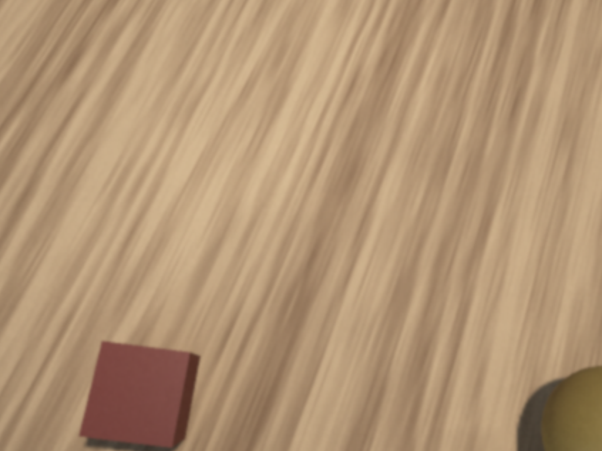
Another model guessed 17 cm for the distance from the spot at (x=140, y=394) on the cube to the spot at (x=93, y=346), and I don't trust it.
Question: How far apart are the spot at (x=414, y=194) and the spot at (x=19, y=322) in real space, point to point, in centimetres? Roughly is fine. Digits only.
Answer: 19

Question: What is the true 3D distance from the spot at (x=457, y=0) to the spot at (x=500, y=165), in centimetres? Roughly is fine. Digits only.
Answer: 10

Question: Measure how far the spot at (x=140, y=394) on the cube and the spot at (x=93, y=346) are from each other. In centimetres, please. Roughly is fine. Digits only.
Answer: 5

